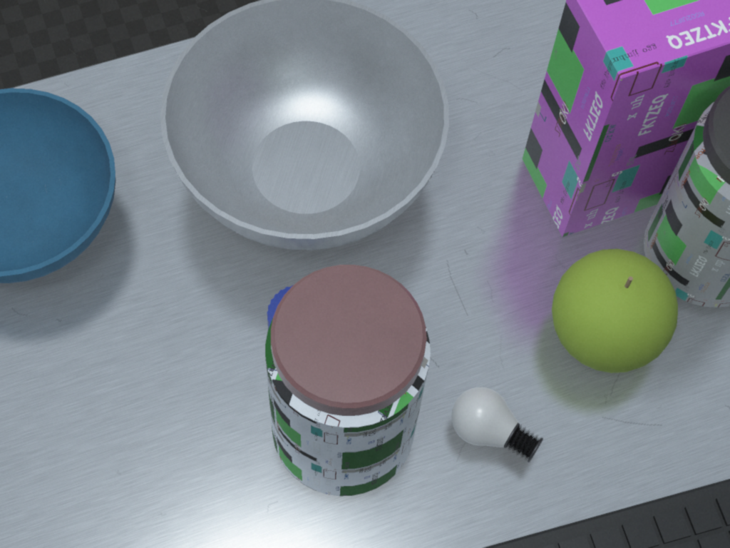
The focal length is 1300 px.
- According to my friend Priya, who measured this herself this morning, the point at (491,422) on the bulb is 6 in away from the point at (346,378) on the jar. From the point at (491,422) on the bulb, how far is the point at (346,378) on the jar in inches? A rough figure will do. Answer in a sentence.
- The segment joining the point at (491,422) on the bulb and the point at (346,378) on the jar has a length of 6 in.
